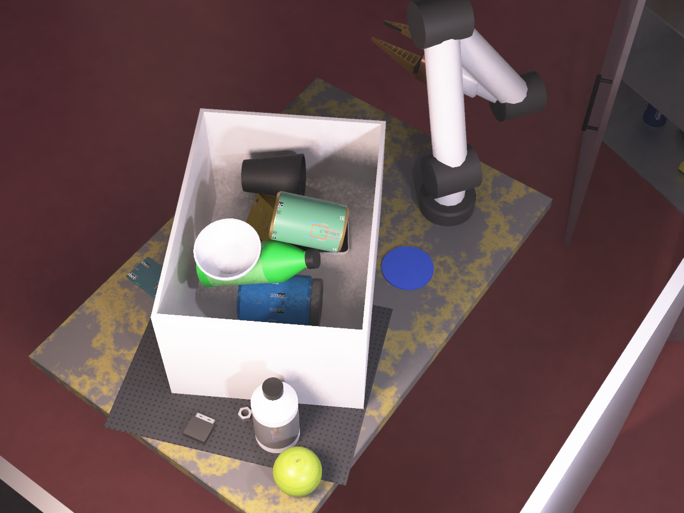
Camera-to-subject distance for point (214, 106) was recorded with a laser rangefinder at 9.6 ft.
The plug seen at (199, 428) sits 5 ft from the camera.
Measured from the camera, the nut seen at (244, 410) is 5.1 ft away.
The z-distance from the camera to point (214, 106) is 9.6 ft.
